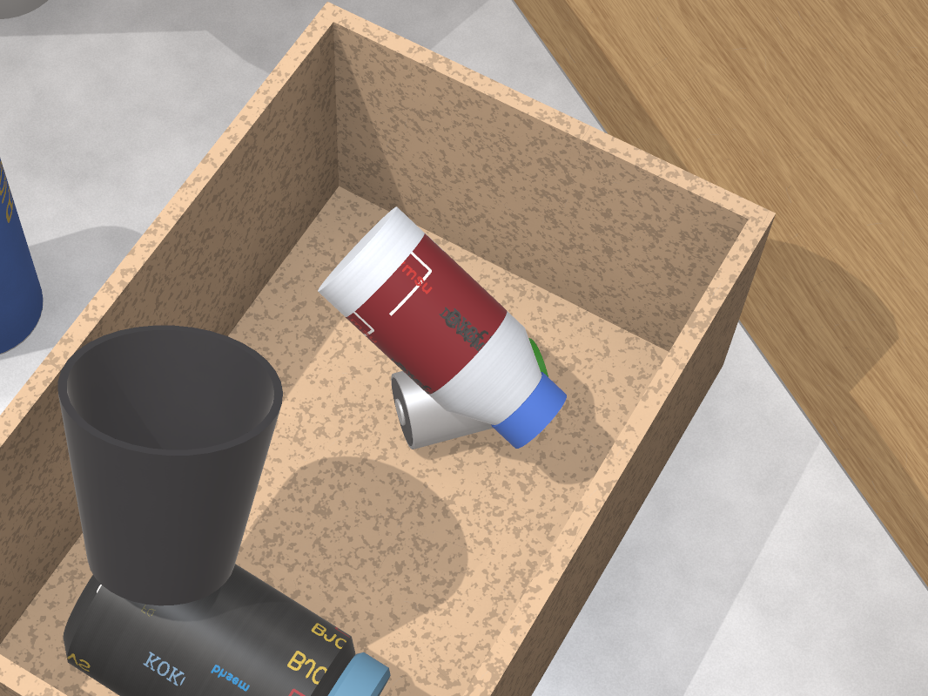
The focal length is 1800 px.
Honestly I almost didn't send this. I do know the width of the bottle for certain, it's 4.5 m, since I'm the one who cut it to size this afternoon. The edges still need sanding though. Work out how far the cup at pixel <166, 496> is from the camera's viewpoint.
about 59.6 cm
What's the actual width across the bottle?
That 4.5 m doesn't fit this picture. I'd estimate 4.5 cm.
